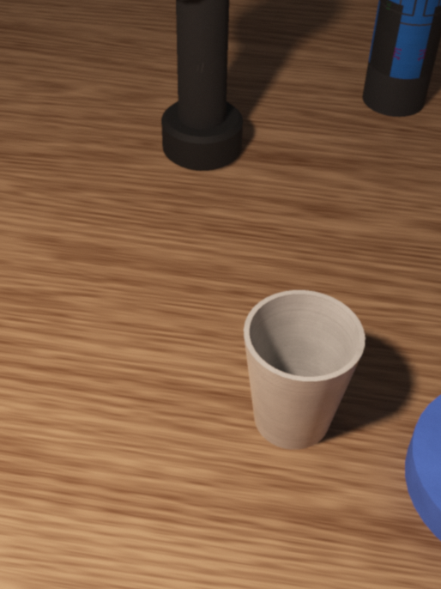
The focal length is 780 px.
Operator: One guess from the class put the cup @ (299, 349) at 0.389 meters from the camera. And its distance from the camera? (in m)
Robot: Approximately 0.49 meters.
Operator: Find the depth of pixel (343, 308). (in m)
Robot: Approximately 0.454 meters.
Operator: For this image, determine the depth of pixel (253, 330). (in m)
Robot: Approximately 0.454 meters.
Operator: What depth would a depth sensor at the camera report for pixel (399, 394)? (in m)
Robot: Approximately 0.514 meters.
